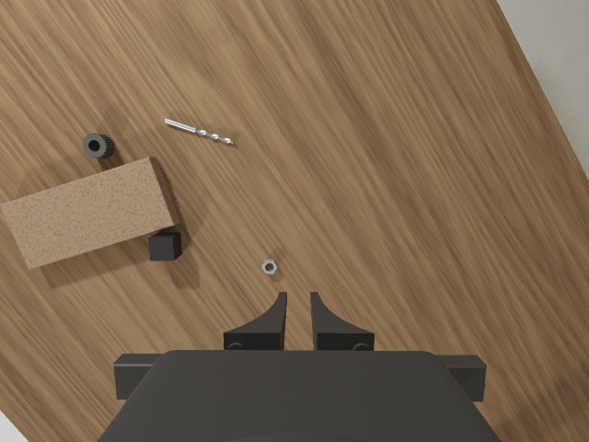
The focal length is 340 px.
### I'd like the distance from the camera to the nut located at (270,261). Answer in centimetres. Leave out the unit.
40.9

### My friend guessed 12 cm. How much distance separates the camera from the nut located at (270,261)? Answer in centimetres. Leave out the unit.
40.9

